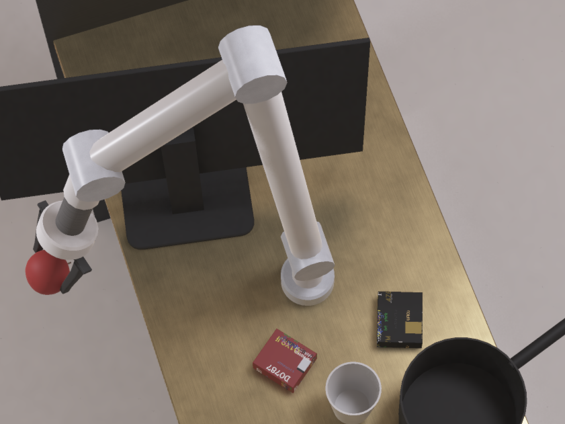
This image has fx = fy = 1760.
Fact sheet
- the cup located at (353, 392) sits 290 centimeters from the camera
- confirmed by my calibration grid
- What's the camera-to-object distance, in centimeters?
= 290
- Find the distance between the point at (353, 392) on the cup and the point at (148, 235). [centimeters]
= 44
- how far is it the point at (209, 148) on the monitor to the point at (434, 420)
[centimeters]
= 57
